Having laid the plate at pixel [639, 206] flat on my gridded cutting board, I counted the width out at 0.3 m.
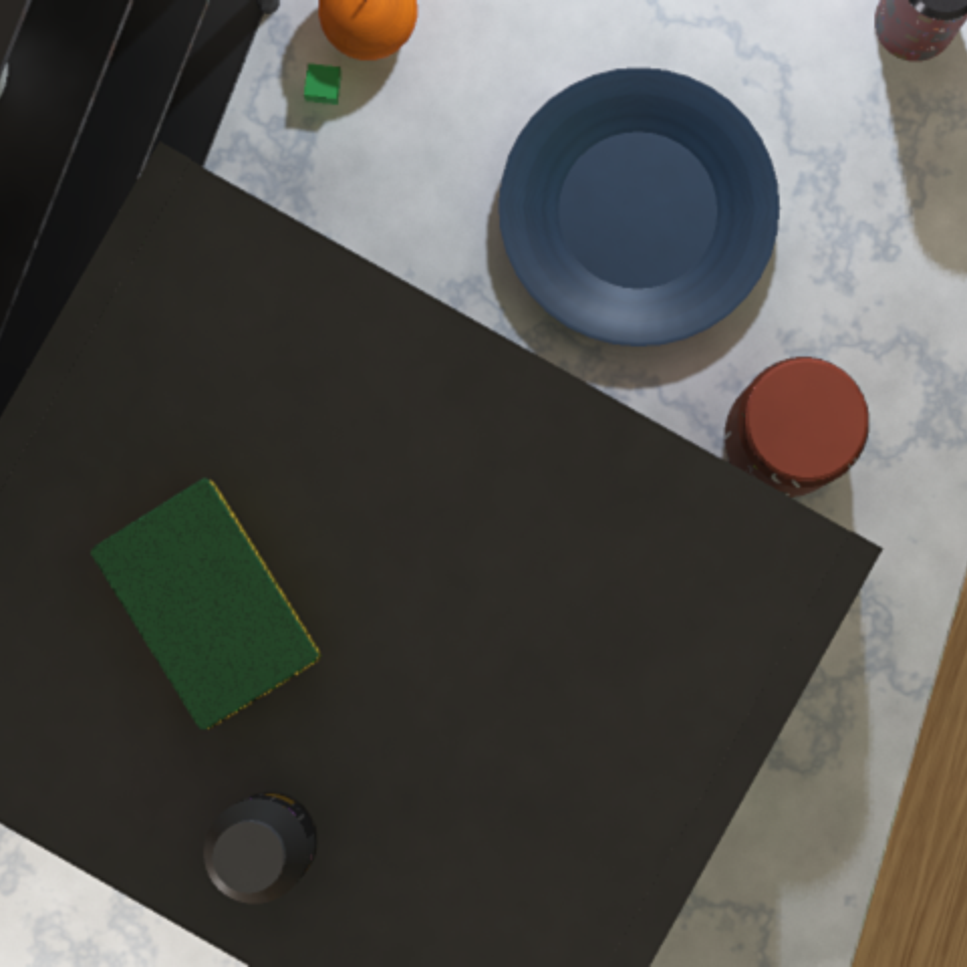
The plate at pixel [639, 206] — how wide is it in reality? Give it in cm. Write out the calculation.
Actual span = 30.0 cm (given)
Answer: 30.0 cm
